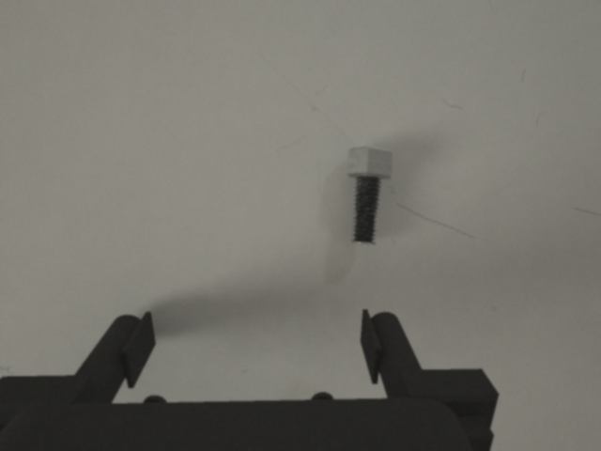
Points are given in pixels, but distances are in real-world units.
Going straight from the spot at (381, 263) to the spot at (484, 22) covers 4.5 inches.
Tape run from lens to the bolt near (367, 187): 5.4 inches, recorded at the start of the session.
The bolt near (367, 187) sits 5.4 inches from the camera.
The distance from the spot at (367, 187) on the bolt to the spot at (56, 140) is 4.2 inches.
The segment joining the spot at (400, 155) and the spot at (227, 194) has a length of 2.8 inches.
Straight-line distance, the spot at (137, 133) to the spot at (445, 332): 5.6 inches.
